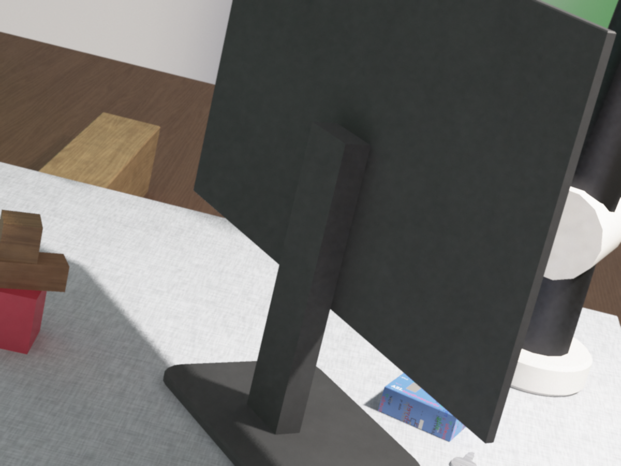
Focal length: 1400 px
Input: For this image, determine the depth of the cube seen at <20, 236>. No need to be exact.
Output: Around 1.26 metres.
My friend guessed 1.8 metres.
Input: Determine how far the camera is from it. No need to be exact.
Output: Around 1.26 metres.
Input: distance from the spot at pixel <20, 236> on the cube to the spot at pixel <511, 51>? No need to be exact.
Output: Around 0.5 metres.
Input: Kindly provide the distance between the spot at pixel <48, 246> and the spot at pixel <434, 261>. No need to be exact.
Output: Around 0.6 metres.
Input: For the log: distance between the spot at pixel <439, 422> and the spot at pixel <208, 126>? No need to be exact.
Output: Around 0.37 metres.
